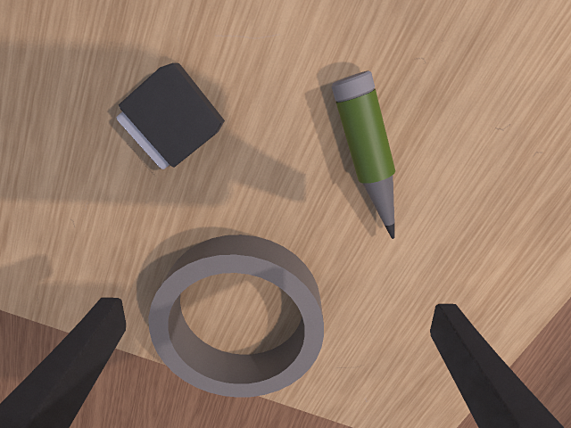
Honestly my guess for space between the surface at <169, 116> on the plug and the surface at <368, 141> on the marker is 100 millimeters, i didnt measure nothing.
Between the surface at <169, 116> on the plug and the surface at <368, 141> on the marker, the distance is 93 millimeters.
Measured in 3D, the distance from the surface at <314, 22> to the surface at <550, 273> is 193 millimeters.
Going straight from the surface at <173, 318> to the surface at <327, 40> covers 170 millimeters.
